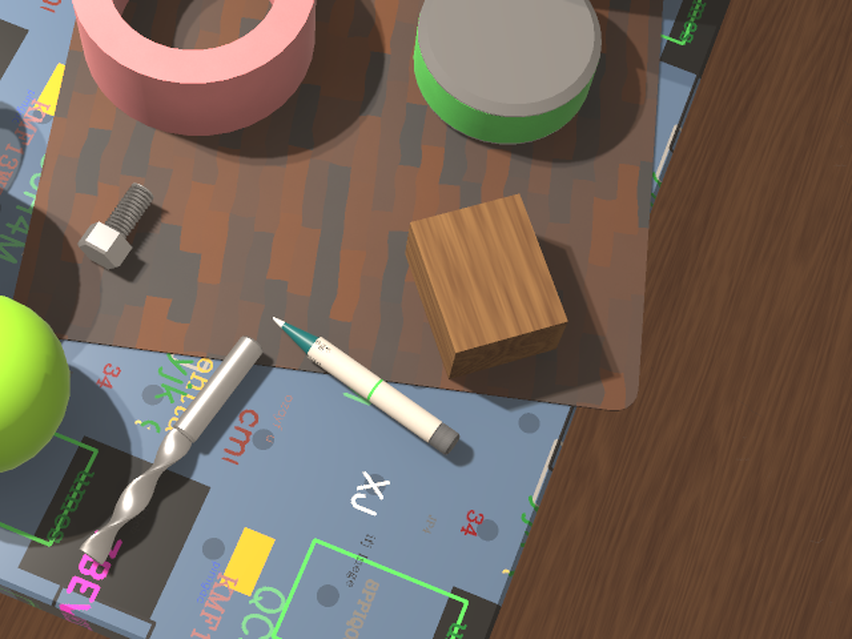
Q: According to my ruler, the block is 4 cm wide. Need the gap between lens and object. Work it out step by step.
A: True size ≈ 4.0 cm (from the question)
Opposite edges: (424, 305), (545, 264)
Size in the image = √((545 − 424)² + (305 − 264)²) = 128 px
Focal length ≈ 1610 px
Depth = focal length × true size ÷ size in the image = 1610 × 4.0 ÷ 128 = 50.3 cm
